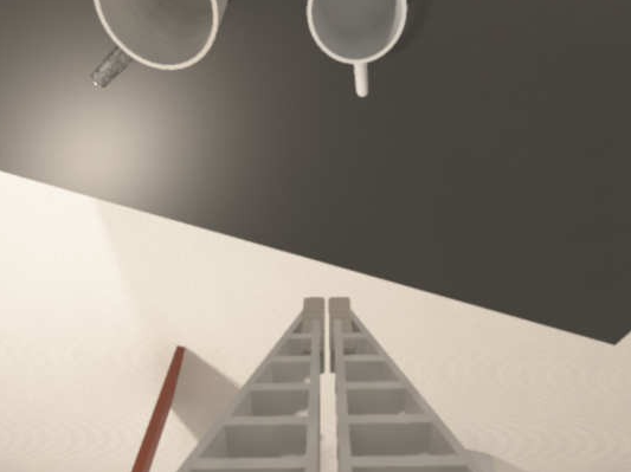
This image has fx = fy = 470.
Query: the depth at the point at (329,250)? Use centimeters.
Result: 56.4 centimeters
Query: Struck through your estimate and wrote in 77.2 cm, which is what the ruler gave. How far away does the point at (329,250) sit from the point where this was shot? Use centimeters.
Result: 77.2 centimeters
